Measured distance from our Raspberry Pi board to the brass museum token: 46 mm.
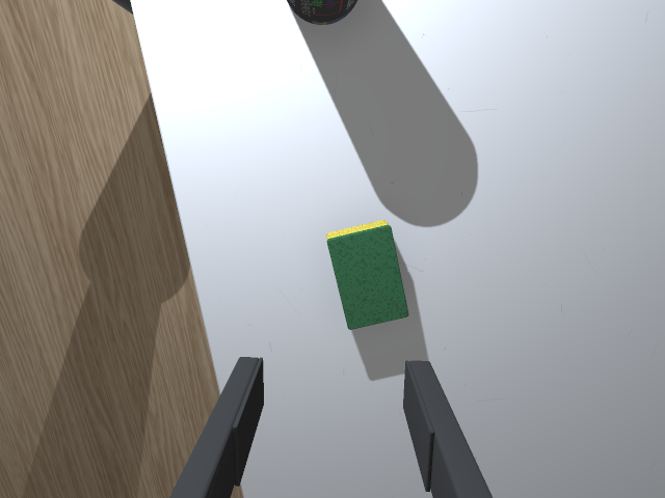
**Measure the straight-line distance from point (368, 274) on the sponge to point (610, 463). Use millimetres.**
421 mm

